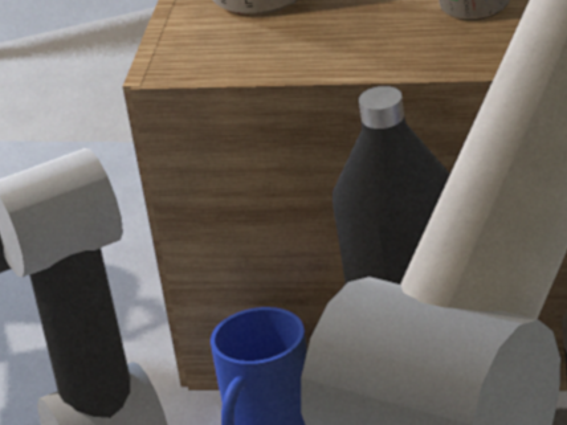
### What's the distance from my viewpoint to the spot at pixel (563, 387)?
approximately 224 centimetres

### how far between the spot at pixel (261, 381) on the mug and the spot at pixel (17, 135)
approximately 123 centimetres

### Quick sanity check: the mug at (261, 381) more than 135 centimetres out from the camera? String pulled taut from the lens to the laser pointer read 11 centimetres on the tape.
yes

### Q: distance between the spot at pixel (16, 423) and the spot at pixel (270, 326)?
approximately 23 centimetres

